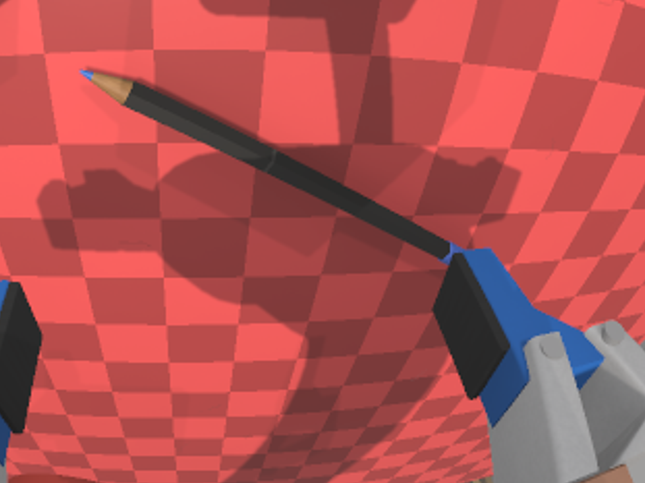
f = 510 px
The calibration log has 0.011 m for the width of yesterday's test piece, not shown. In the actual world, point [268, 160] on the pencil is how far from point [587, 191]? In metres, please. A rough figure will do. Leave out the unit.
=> 0.13
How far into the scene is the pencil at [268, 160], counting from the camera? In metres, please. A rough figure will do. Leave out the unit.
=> 0.13
